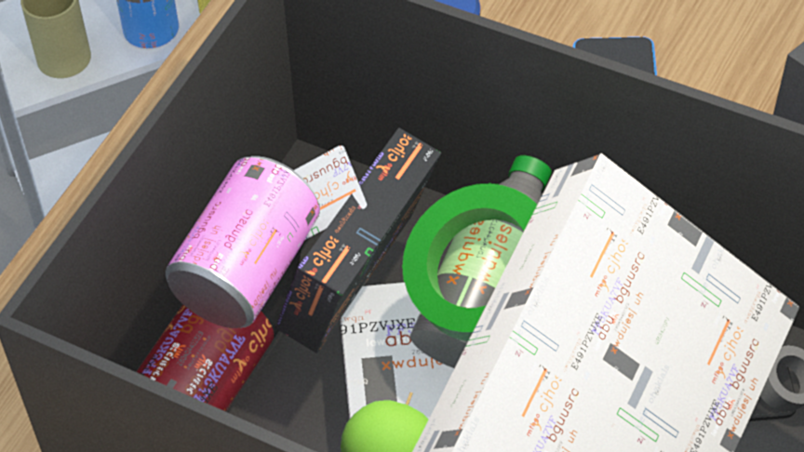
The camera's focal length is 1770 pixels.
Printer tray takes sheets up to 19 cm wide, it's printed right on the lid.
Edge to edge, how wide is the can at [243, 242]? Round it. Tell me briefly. Somewhere near 7 cm.
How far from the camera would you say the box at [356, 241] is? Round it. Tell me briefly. Maybe 132 cm.
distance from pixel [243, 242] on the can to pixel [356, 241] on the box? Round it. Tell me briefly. 10 cm
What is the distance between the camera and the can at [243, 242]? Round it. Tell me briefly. The can at [243, 242] sits about 127 cm away.
